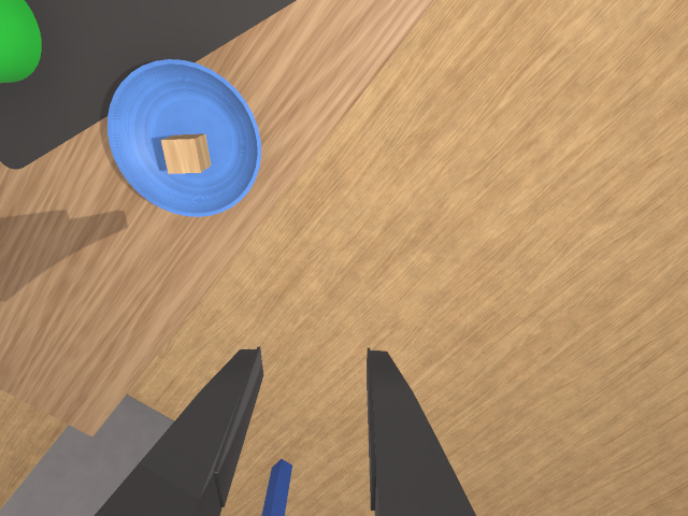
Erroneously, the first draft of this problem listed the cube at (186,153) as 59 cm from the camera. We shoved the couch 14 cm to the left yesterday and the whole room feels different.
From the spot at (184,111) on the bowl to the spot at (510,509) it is 210.7 cm.
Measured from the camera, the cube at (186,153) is 31.4 cm away.
